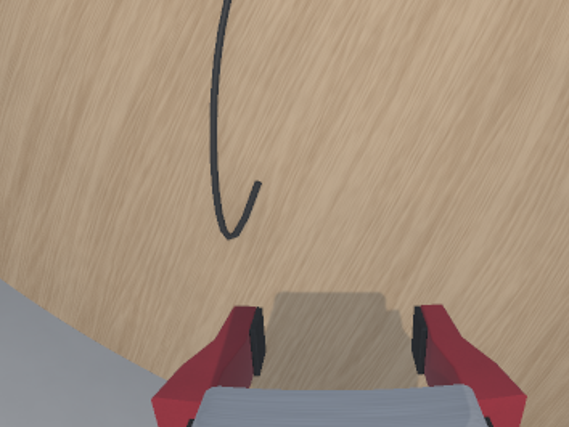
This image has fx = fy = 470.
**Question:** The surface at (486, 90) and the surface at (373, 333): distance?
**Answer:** 22 cm.

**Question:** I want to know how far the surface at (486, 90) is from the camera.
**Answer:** 31.9 cm.

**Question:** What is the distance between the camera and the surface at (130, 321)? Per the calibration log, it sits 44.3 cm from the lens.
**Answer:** 44.3 cm.

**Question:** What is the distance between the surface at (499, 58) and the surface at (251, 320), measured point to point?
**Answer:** 28.7 cm.

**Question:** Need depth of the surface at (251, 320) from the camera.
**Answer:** 19 cm.

